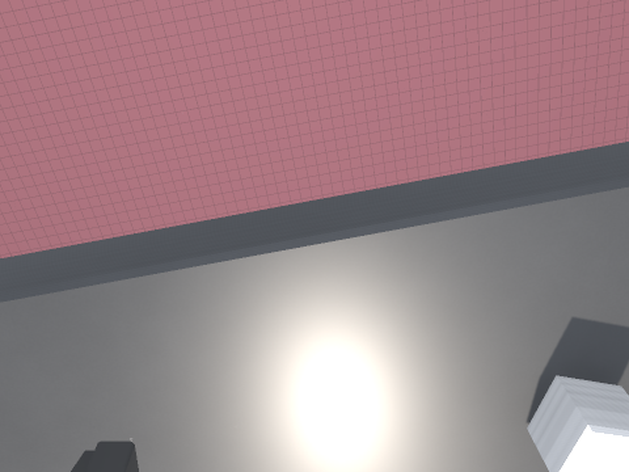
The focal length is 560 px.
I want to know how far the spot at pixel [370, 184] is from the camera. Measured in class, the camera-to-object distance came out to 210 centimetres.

210 centimetres.

